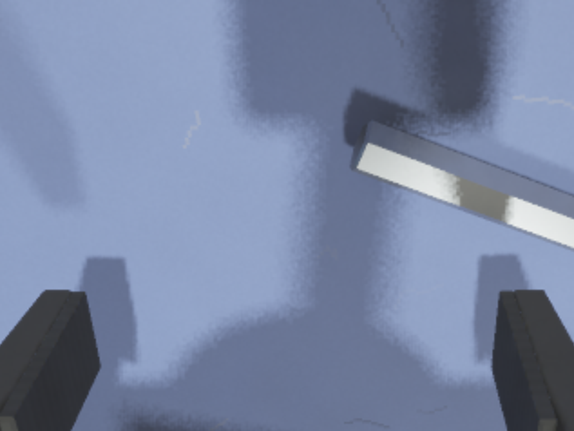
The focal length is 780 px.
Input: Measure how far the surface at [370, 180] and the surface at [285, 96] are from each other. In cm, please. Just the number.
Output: 2.1
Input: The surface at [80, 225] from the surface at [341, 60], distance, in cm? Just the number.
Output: 5.7
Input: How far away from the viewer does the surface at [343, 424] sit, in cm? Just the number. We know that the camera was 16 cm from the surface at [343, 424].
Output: 16
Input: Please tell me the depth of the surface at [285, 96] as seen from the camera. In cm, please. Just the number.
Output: 12.9
